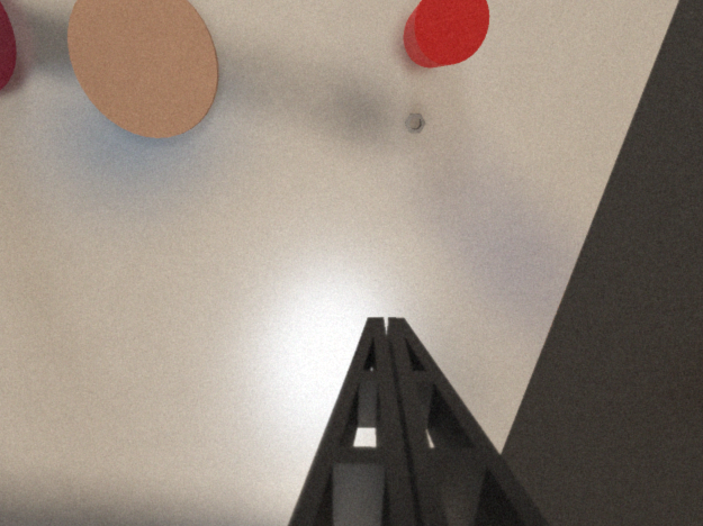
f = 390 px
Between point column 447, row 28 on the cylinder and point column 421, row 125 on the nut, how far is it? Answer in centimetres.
Just about 7.9 centimeters.
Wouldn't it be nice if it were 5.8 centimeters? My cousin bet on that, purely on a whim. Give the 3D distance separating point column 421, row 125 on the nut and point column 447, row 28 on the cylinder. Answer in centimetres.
Looks like 7.9 centimeters.
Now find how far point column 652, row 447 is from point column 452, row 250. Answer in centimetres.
Looks like 169 centimeters.
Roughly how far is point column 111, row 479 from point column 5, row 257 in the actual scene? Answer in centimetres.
roughly 28.8 centimeters
